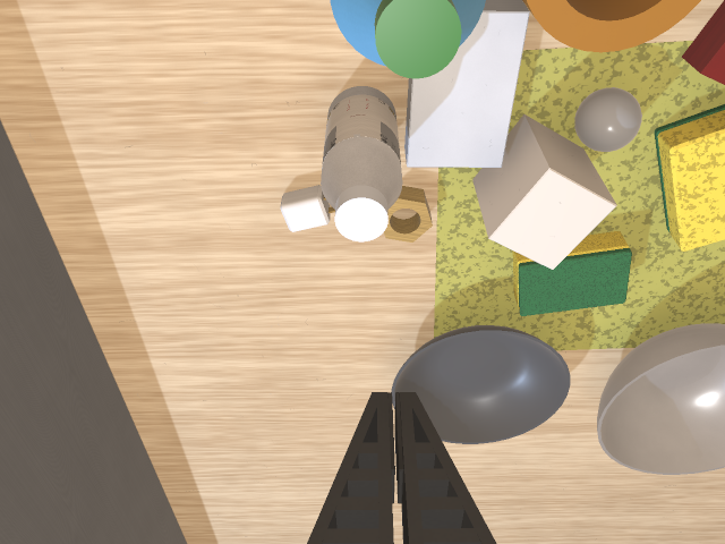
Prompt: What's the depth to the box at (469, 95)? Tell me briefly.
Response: It's about 388 millimeters away.

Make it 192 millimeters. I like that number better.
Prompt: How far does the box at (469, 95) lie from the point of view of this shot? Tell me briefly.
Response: Close to 388 millimeters.

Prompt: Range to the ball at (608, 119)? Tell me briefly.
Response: Roughly 389 millimeters from the viewpoint.

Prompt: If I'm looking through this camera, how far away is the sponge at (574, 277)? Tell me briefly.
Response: The camera is 487 millimeters from the sponge at (574, 277).

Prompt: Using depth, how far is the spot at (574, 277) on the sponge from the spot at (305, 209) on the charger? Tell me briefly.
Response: I get 227 millimeters.

